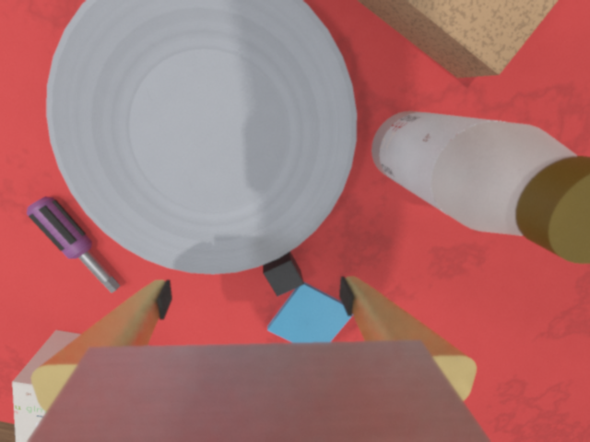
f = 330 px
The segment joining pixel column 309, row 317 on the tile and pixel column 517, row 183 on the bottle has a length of 182 mm.
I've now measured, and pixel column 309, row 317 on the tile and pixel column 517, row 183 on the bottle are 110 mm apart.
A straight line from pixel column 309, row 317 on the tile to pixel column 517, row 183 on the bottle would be 110 mm long.
